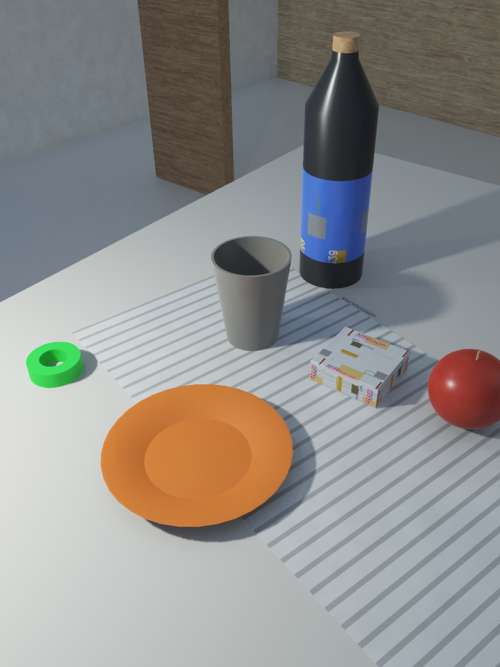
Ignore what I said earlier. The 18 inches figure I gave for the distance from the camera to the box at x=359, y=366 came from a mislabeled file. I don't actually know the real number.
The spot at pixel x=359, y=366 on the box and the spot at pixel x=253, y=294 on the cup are 6 inches apart.
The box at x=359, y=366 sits 28 inches from the camera.
